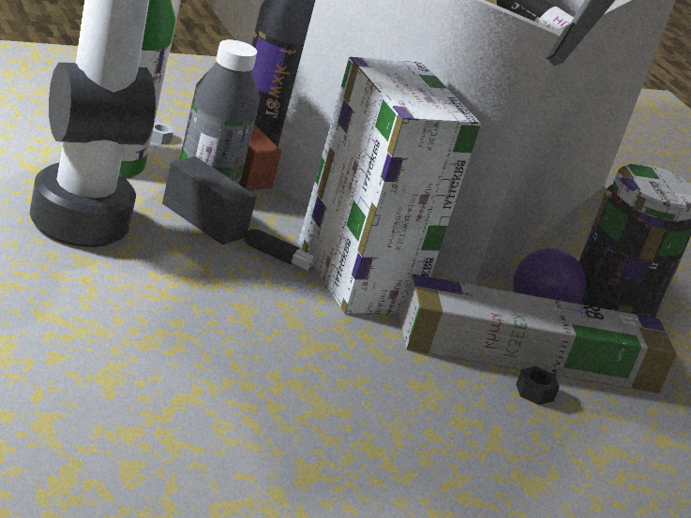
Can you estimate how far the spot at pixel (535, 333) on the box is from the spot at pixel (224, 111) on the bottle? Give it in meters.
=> 0.297 m
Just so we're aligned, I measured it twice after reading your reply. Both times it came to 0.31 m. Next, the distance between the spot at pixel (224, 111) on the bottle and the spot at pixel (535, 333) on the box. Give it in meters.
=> 0.31 m
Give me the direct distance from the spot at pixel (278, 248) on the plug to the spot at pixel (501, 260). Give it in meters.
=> 0.205 m
